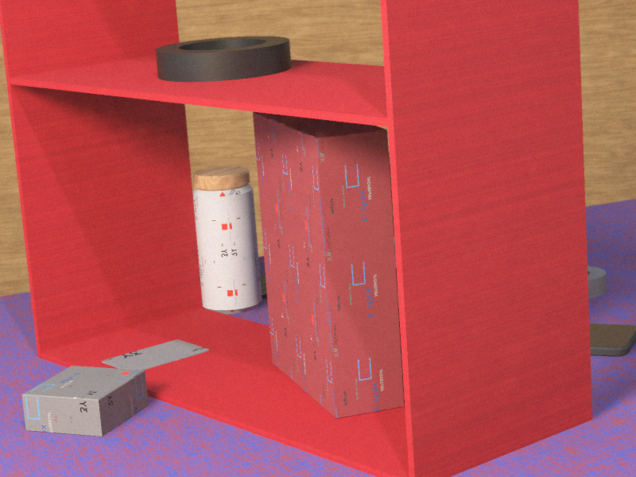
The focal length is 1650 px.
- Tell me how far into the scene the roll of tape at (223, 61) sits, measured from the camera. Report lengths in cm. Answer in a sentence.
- It's 136 centimetres away.
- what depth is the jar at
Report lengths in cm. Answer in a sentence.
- The depth is 164 centimetres.
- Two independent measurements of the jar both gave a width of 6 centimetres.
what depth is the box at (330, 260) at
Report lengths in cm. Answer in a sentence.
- That's 130 centimetres.
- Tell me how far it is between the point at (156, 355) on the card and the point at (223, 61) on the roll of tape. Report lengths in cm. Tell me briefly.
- Straight line: 31 centimetres.
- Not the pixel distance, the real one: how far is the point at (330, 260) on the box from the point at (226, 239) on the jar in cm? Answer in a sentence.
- I get 38 centimetres.
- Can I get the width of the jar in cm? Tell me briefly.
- 6 centimetres, as you mentioned.
